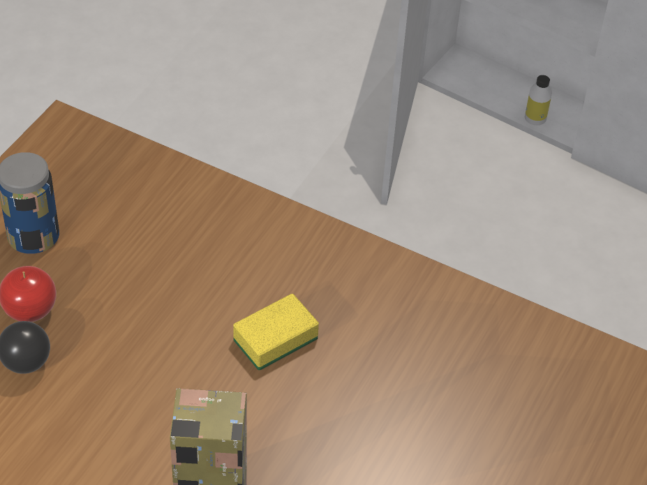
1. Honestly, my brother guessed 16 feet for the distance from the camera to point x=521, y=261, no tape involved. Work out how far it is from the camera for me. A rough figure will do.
Around 10 feet
